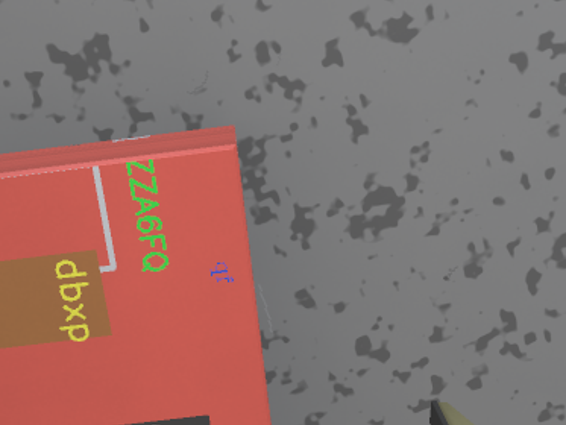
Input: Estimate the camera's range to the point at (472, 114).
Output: 15.3 centimetres
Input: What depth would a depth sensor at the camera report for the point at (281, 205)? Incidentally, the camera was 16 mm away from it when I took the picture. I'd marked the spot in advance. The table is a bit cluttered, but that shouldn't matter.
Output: I think there's been a mix-up: it looks like 15.5 centimetres, not 16 mm.
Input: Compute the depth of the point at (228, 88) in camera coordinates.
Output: 14.7 centimetres
